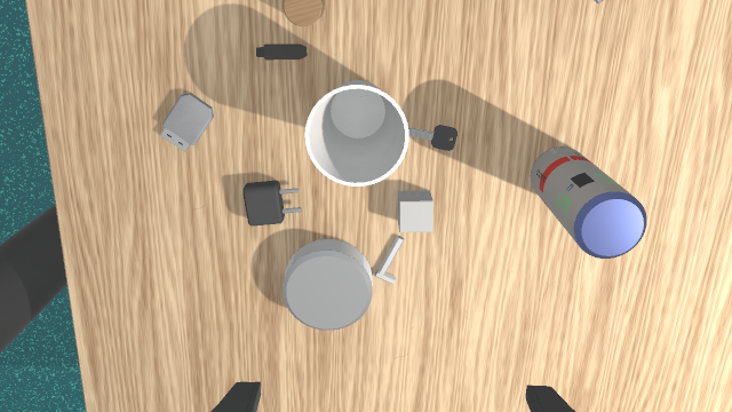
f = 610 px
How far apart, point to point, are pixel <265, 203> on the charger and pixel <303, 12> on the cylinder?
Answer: Around 17.3 cm, point to point.
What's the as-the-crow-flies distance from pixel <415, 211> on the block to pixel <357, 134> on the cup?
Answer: About 8.7 cm, straight-line.
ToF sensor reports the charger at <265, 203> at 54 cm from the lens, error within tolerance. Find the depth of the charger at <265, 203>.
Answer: It's 54 cm, as stated.
